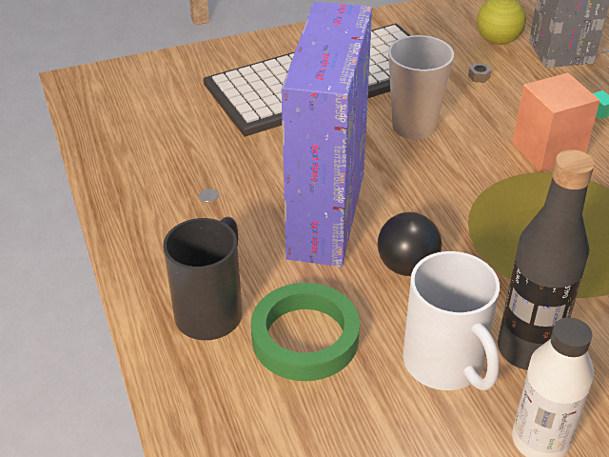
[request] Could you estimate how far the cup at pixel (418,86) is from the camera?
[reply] The cup at pixel (418,86) has a depth from the camera of 42in.
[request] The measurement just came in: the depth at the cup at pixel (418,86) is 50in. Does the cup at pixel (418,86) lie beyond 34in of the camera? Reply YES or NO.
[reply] YES
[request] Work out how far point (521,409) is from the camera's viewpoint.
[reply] The depth at point (521,409) is 36.5in.
